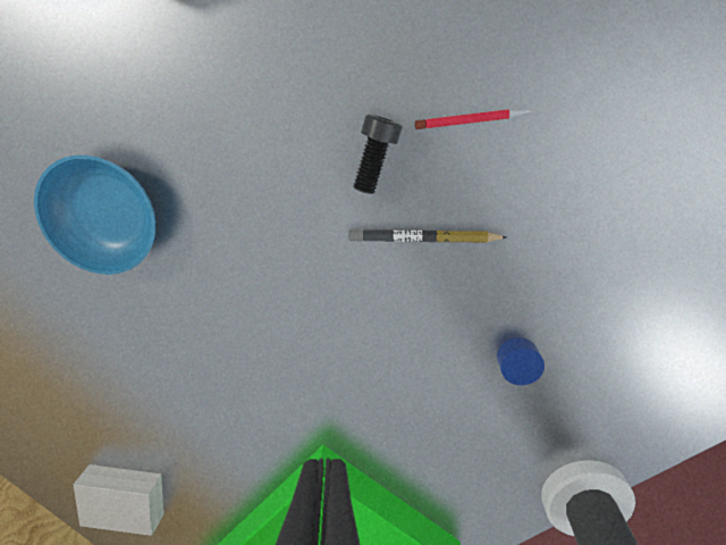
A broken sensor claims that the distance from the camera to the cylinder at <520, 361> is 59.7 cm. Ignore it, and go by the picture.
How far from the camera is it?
Roughly 44.2 cm.

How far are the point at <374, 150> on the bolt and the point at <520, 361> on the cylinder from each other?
That's roughly 23.3 cm.

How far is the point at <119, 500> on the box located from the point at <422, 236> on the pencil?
About 43.8 cm, straight-line.

